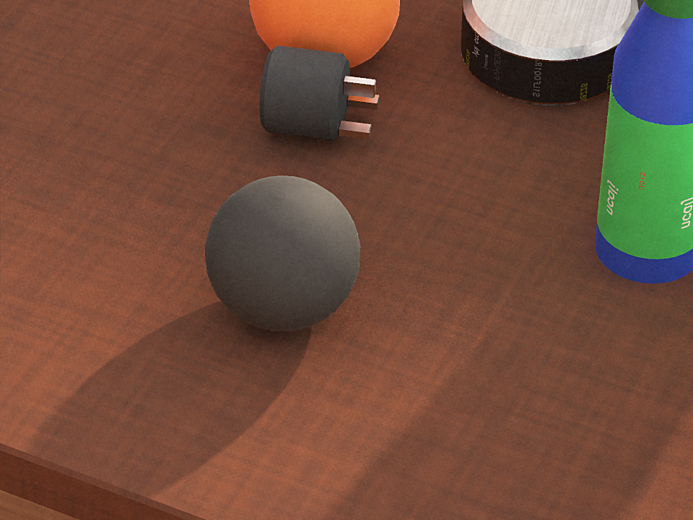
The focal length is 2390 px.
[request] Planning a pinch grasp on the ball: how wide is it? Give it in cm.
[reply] 6.6
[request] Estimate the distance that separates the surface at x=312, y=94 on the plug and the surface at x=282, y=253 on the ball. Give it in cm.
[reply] 13.5
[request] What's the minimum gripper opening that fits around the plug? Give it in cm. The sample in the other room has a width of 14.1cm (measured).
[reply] 4
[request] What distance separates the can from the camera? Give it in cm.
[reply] 113
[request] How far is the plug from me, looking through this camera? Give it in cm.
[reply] 110.5
